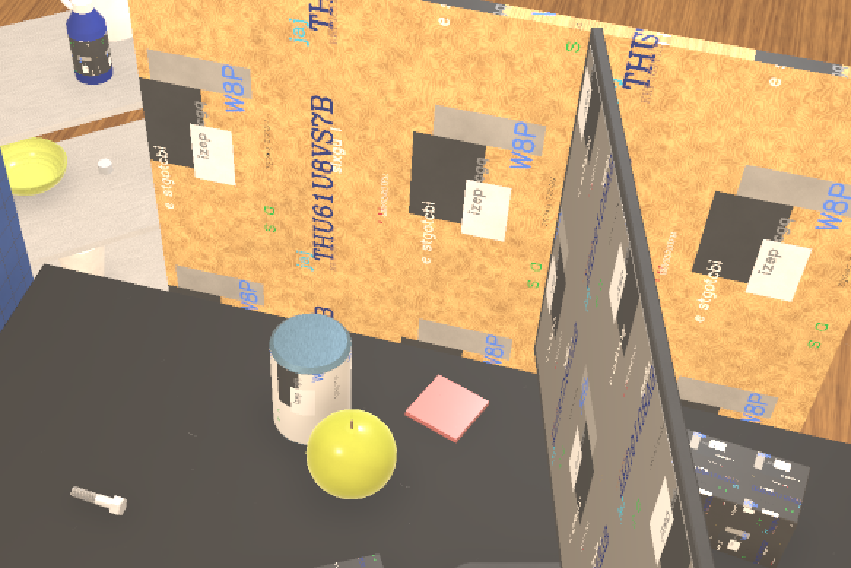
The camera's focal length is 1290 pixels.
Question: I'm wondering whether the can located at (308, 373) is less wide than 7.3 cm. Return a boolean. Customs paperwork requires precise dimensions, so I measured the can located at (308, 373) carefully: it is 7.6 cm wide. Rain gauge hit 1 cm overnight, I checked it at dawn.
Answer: False

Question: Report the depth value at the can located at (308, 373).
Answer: 121.8 cm

